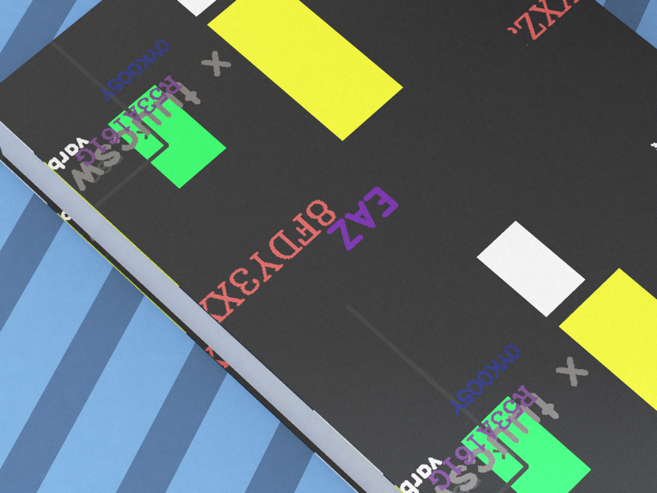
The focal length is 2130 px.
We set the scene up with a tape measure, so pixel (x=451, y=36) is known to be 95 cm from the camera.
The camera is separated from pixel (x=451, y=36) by 95 cm.
